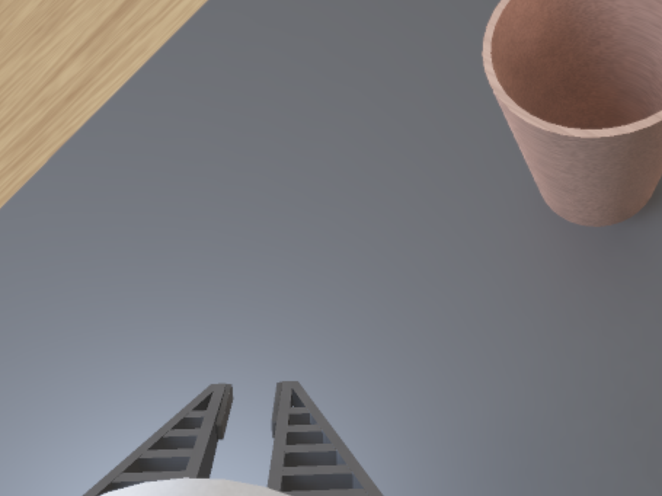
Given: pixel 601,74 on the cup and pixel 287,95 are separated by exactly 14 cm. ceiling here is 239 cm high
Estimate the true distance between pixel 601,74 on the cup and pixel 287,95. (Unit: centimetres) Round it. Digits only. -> 14
